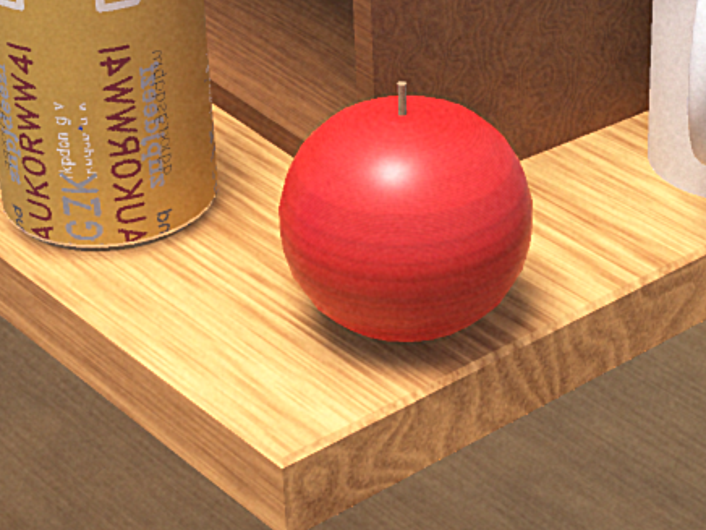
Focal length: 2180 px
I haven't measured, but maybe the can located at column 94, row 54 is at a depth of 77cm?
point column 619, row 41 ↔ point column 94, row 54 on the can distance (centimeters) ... 19.6
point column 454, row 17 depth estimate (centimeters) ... 71.8
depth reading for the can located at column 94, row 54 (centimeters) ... 68.1
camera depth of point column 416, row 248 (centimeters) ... 62.7
